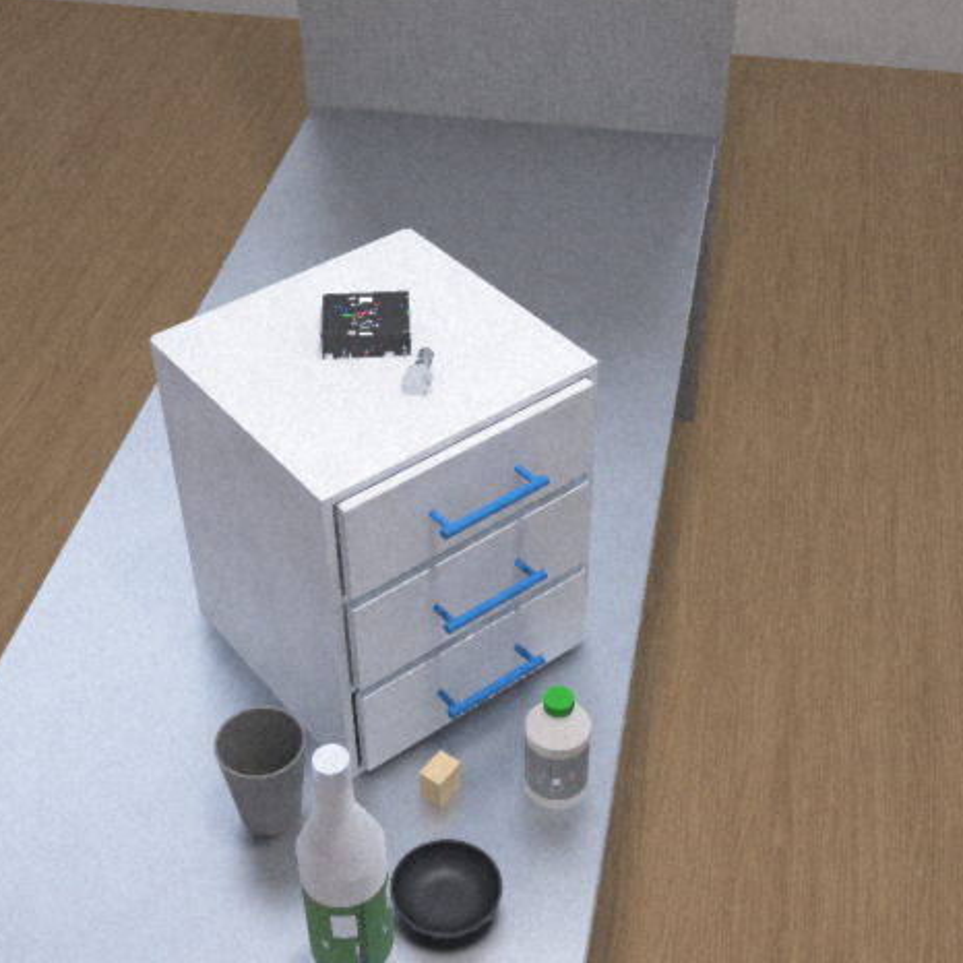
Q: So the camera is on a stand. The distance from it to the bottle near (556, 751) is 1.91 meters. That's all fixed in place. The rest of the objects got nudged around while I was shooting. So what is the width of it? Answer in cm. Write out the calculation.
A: Depth = 191.0 cm (from the question)
Opposite edges: (525, 748), (587, 748)
Apparent size = 587 - 525 = 62 px
Focal length ≈ 1560 px
True size = depth * apparent size / focal length = 191.0 * 62 / 1560 = 7.6 cm
